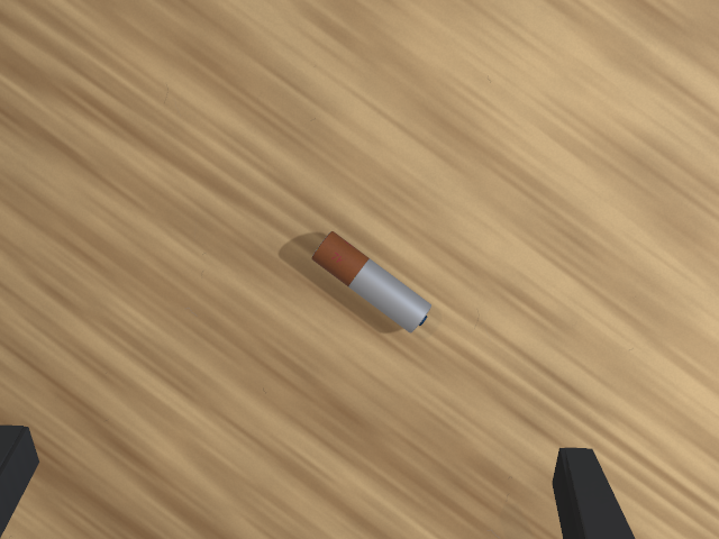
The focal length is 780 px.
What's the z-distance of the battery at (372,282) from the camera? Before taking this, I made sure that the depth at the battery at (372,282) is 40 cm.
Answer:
40 cm
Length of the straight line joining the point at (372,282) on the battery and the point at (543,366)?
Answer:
Approx. 10.2 cm
